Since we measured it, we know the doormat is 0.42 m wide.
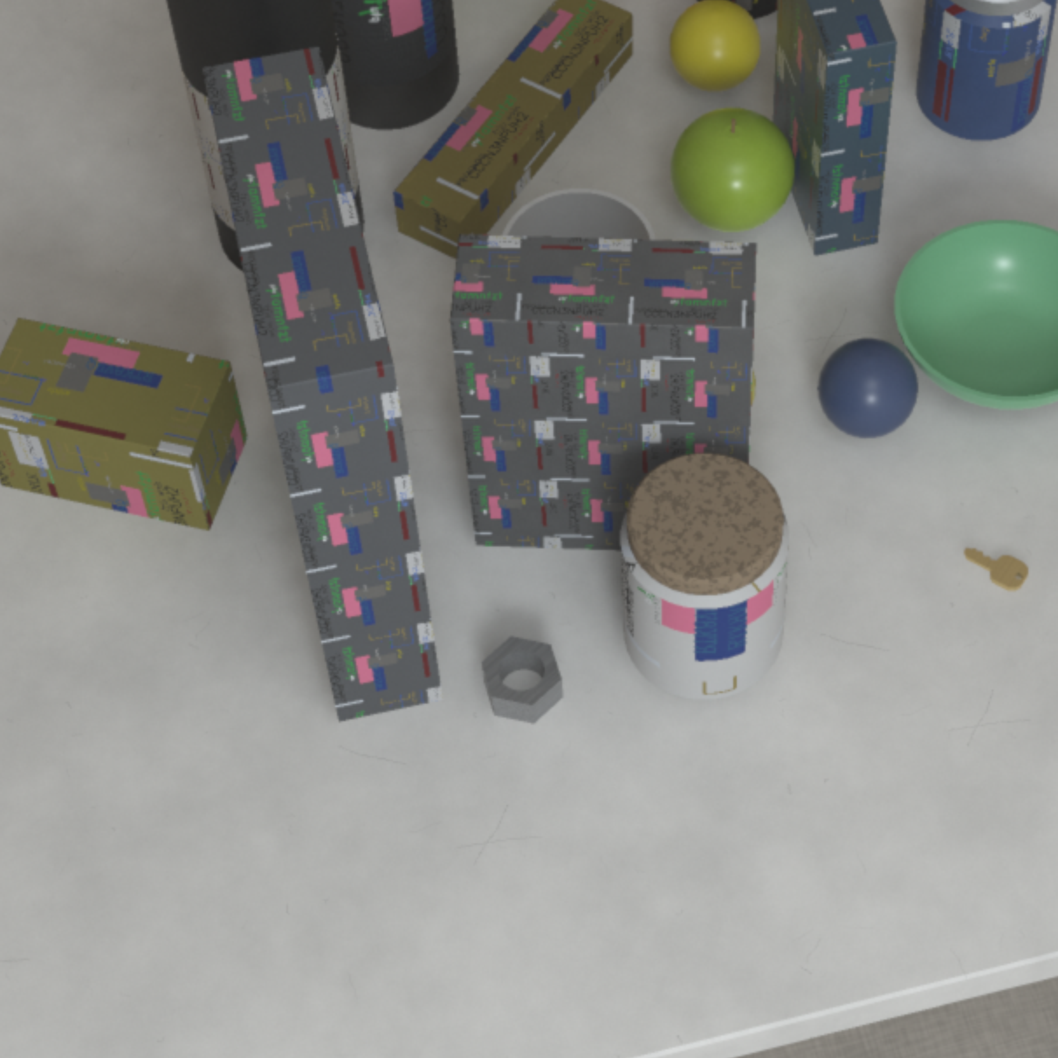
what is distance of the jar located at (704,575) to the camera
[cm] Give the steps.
Real size: about 8.4 cm
Opposite edges: (622, 576), (786, 576)
Size in the image = 786 - 622 = 164 px
Focal length: about 2720 px
Depth = focal length * real size / size in the image = 2720 * 8.4 / 164 = 139.3 cm
